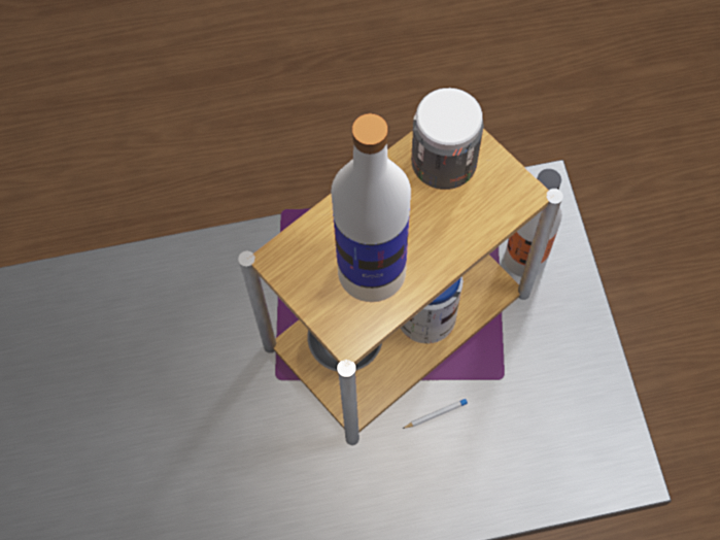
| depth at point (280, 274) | 121.4 cm. |
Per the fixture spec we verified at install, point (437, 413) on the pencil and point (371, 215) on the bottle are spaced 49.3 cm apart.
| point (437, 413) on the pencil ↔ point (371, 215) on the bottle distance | 49.3 cm. |
